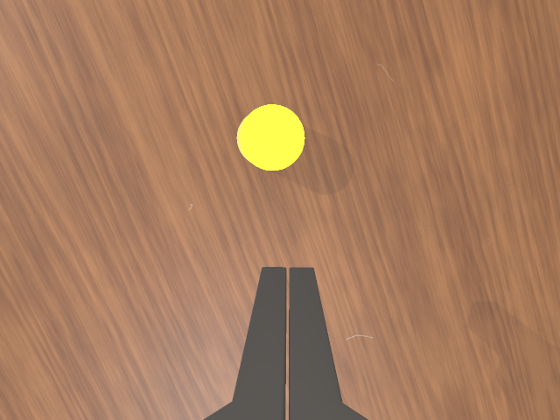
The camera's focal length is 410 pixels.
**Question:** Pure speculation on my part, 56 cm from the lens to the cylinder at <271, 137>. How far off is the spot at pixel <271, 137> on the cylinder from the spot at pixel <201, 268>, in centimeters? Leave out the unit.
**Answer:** 9

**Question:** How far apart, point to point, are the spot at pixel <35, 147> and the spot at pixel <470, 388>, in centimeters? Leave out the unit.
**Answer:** 31

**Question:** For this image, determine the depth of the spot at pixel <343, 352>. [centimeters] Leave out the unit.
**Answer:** 26

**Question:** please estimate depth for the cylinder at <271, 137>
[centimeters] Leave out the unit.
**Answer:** 20

